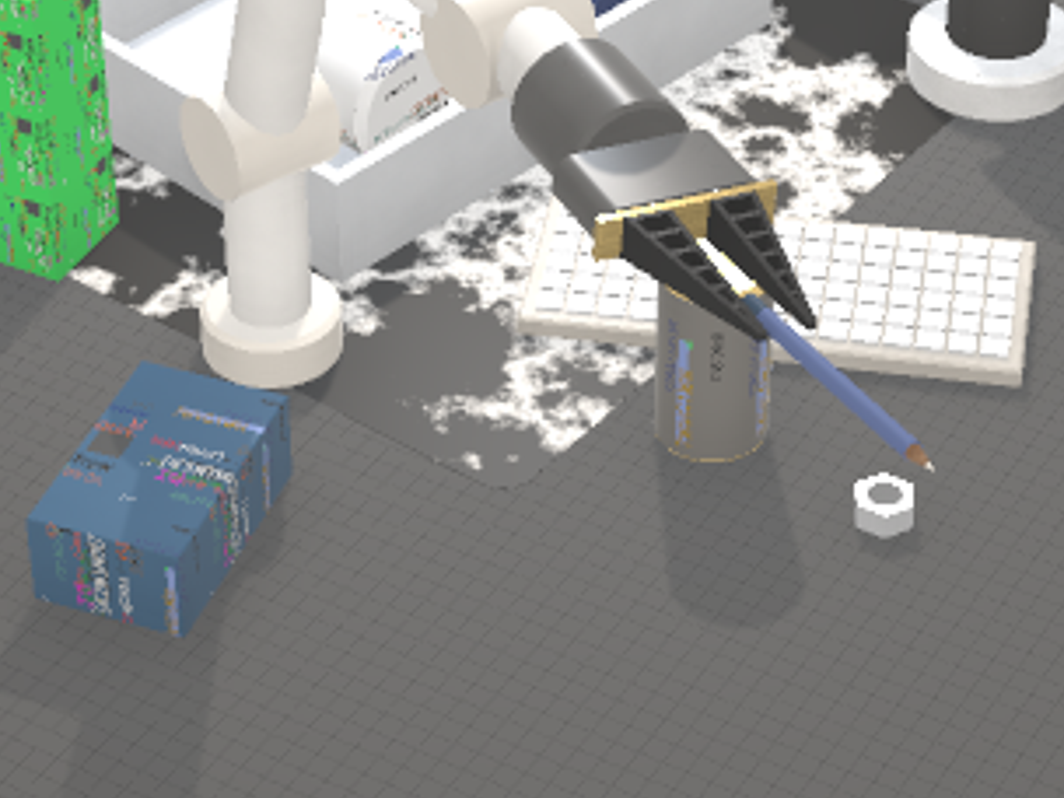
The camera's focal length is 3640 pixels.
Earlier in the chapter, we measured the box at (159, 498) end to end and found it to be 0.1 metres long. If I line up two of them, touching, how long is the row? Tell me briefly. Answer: That comes to 0.2 metres.
